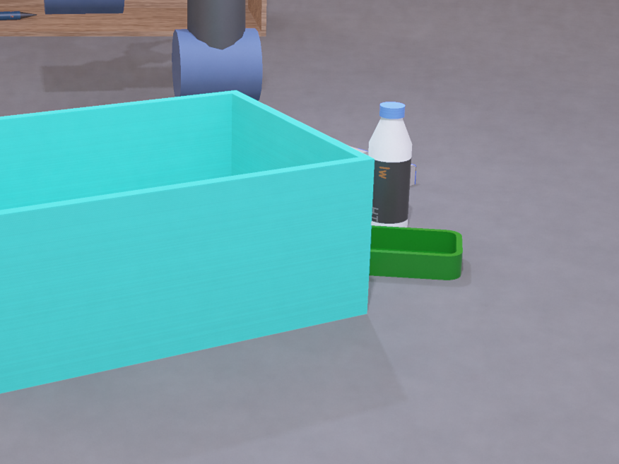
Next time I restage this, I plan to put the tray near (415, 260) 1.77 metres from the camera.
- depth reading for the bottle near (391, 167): 1.6 metres
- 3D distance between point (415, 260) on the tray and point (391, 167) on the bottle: 0.15 metres
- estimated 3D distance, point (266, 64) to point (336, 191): 1.15 metres
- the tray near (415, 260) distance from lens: 1.49 metres
